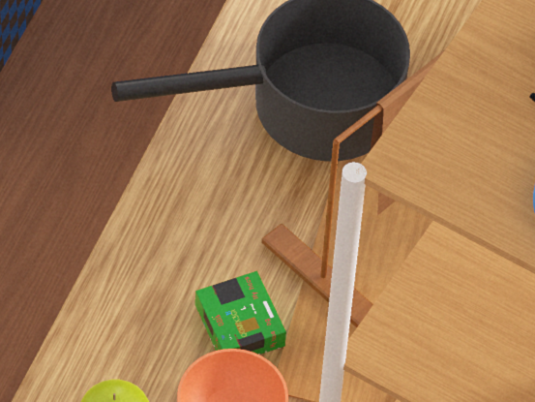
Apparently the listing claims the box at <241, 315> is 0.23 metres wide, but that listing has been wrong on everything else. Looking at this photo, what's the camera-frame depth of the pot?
3.1 metres

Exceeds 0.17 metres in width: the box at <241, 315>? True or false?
false

